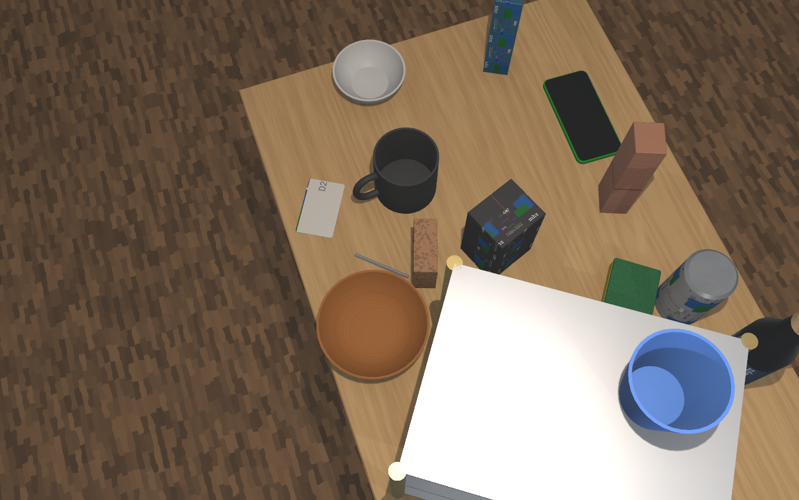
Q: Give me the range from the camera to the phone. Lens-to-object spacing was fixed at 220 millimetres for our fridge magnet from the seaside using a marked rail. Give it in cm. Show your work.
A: Physical span ≈ 7.4 cm
Opposite edges: (560, 126), (603, 107)
Span in the image = √((603 − 560)² + (126 − 107)²) = 47 px
Focal length ≈ 750 px
Distance from the camera = focal length × physical span ÷ span in the image = 750 × 7.4 ÷ 47 = 118.1 cm
